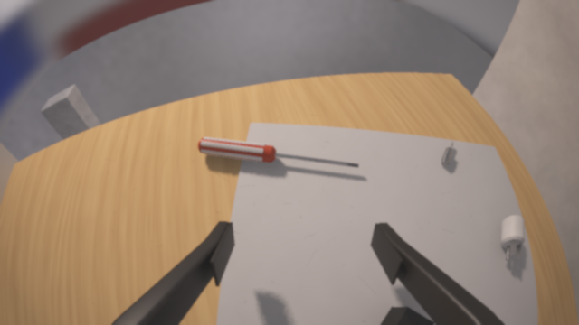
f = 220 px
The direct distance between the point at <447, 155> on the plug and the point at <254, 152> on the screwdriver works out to 19.9 centimetres.
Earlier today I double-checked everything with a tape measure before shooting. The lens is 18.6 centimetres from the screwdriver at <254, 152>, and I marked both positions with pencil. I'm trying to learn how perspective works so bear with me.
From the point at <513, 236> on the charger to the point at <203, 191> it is 30 centimetres.
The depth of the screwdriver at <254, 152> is 18.6 centimetres.
